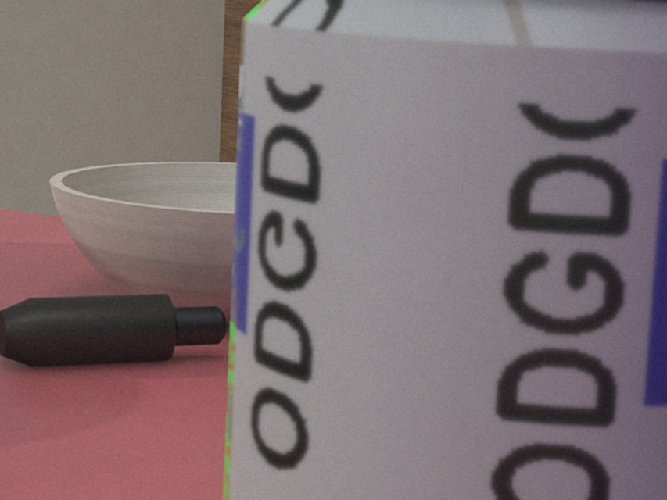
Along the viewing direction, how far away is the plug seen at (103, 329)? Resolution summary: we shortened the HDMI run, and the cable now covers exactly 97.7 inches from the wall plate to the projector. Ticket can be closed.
15.9 inches
